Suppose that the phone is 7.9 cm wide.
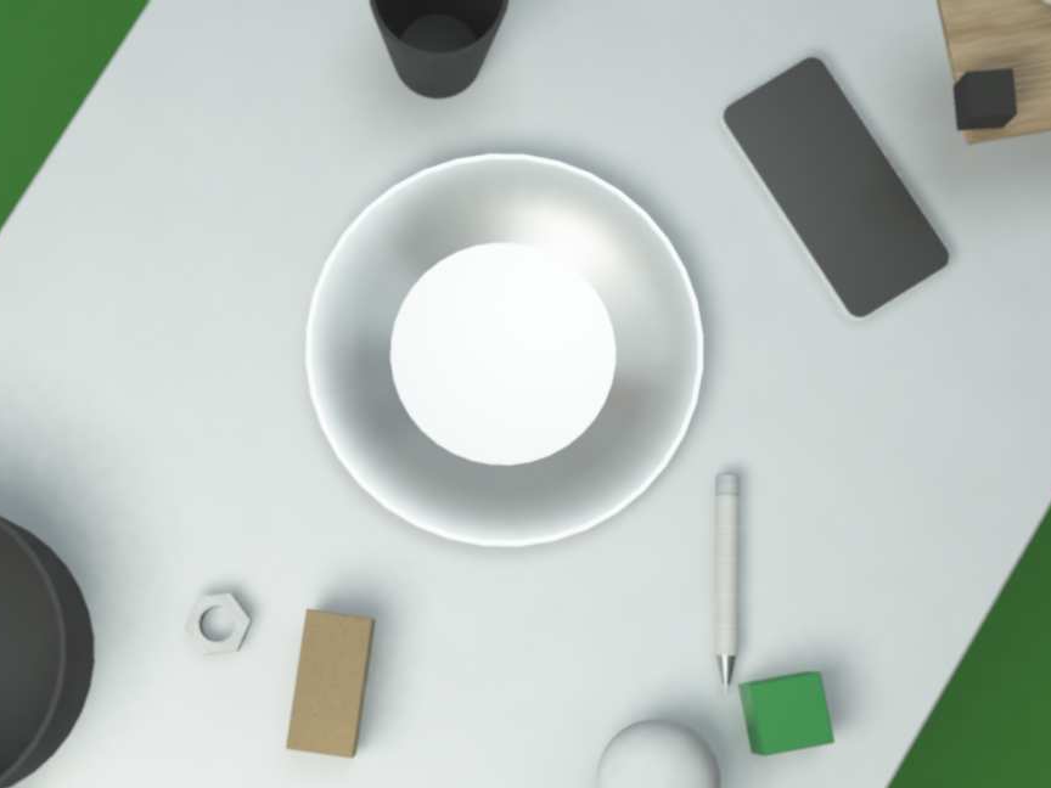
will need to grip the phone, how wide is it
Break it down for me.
Real span: about 7.9 cm (given)
So the width is 7.9 cm.
